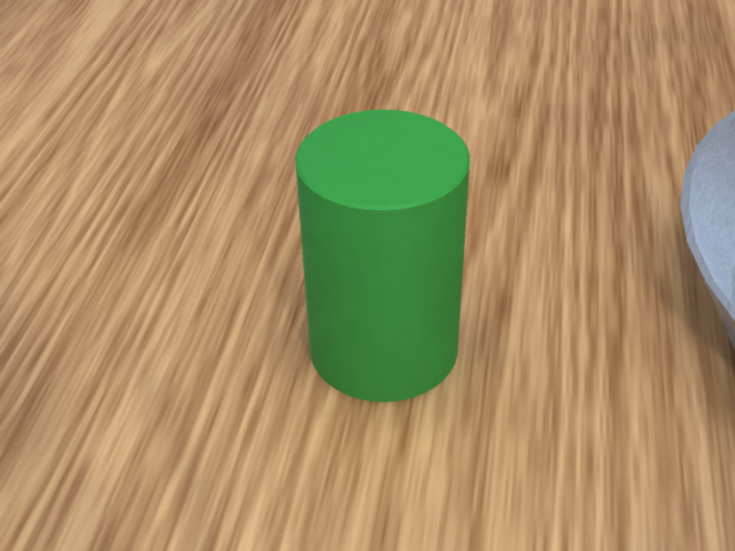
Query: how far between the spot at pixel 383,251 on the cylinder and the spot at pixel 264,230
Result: ~0.133 m
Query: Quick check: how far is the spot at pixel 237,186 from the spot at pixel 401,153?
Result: ~0.153 m
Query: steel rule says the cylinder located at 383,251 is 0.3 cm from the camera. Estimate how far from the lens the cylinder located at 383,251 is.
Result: I think there's been a mix-up: it looks like 0.305 m, not 0.3 cm.
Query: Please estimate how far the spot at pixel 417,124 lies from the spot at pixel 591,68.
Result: ~0.232 m
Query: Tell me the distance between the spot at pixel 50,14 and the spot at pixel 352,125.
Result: ~0.33 m
